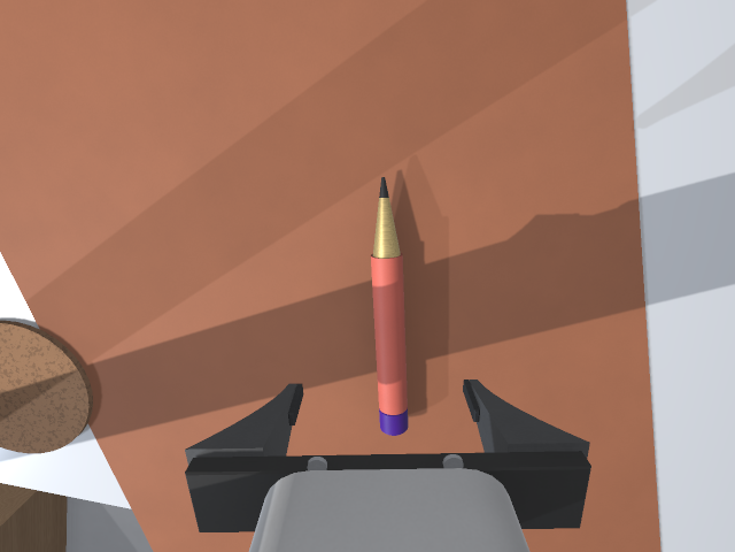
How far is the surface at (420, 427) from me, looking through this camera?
25.3 cm

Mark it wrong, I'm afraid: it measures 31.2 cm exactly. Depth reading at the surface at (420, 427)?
31.2 cm

